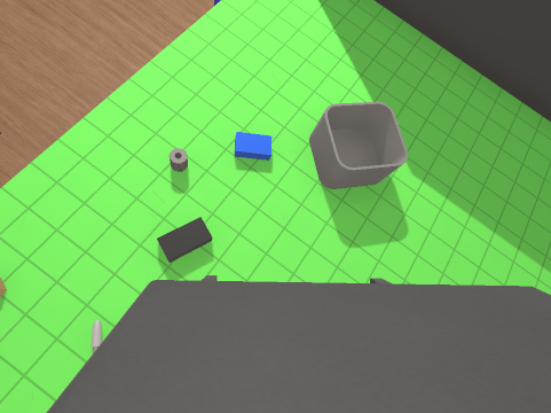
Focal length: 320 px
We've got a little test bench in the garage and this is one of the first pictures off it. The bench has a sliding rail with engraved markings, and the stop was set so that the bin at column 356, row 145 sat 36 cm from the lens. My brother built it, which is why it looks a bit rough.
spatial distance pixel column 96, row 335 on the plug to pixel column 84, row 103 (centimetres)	94
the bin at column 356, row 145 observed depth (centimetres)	36
